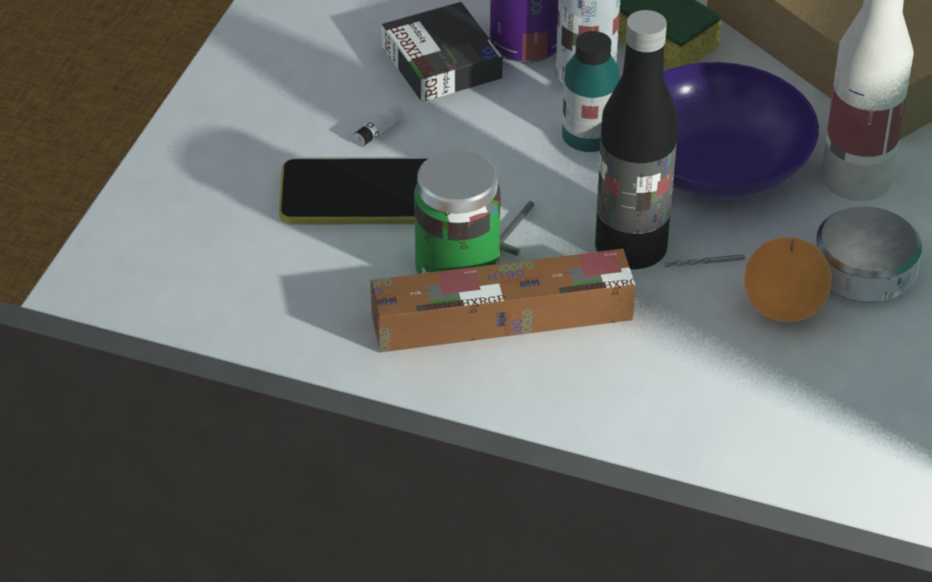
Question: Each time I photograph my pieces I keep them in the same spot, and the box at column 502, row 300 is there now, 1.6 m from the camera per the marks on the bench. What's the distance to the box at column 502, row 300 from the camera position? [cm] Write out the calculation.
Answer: Distance ≈ 160.0 cm, as given
Answer: 160.0 cm
